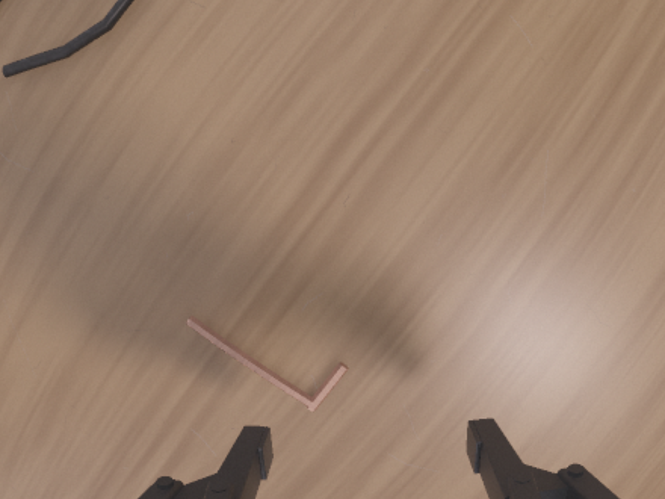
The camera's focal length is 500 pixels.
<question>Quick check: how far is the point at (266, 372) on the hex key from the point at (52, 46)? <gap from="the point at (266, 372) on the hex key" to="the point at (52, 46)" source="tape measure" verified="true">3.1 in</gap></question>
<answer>3.1 in.</answer>
